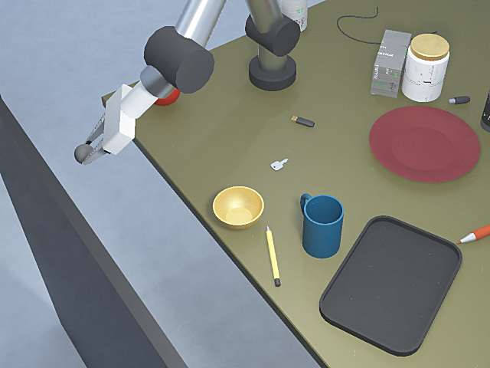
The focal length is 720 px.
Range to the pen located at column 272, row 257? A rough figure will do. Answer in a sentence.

Seen from the camera, the pen located at column 272, row 257 lies at a depth of 1.3 metres.

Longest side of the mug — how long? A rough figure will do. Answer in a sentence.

Along its longest axis, the mug measures 0.1 metres.

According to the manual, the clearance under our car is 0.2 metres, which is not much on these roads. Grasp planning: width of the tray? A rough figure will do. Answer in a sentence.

Measured across, the tray comes to 0.2 metres.

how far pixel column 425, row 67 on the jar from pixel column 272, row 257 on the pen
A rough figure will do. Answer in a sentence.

Measured in 3D, the distance from pixel column 425, row 67 on the jar to pixel column 272, row 257 on the pen is 0.5 metres.

